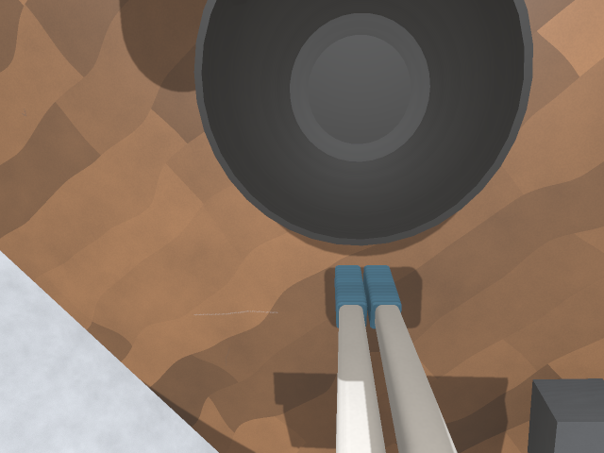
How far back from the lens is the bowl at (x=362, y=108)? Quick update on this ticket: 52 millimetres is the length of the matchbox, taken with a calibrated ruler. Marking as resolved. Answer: 183 millimetres, roughly.
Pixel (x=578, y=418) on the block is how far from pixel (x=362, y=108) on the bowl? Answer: Somewhere around 200 millimetres.
